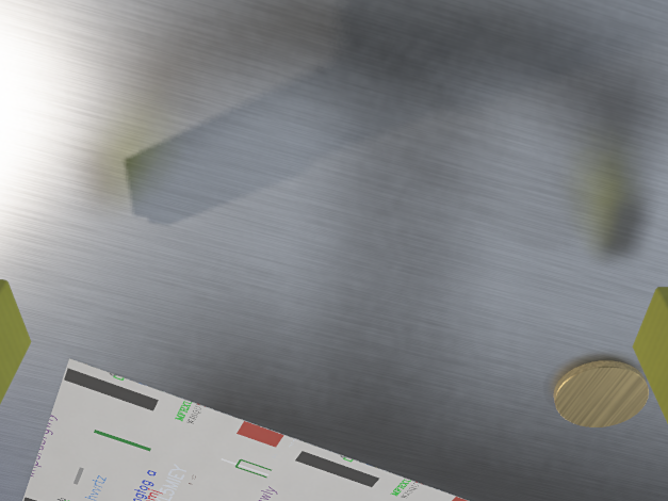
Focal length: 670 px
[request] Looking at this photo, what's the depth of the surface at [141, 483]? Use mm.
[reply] 183 millimeters
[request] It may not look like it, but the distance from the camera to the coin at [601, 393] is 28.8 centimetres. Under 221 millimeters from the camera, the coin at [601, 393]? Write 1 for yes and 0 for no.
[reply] 0
